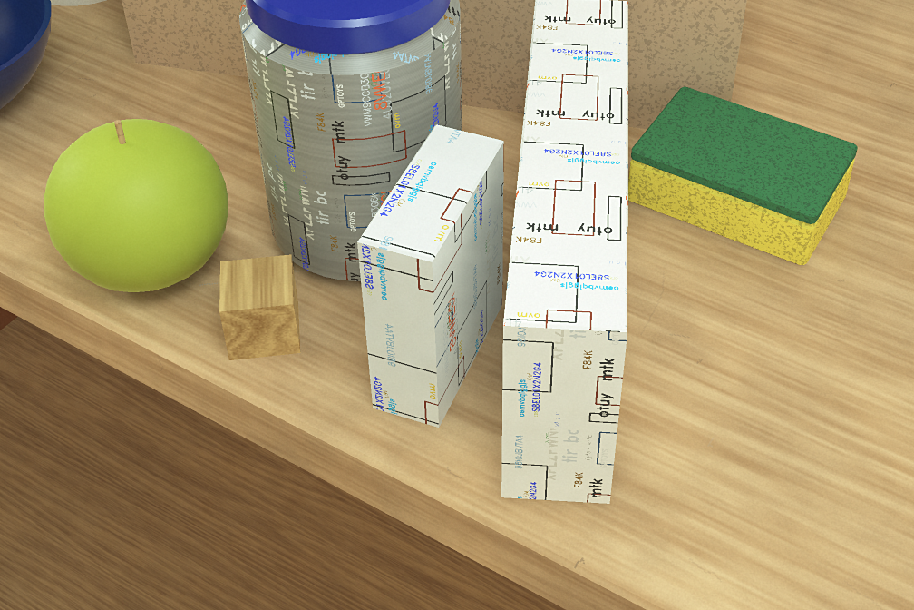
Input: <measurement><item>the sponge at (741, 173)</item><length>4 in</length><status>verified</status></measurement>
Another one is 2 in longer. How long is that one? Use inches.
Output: That comes to 6 in.
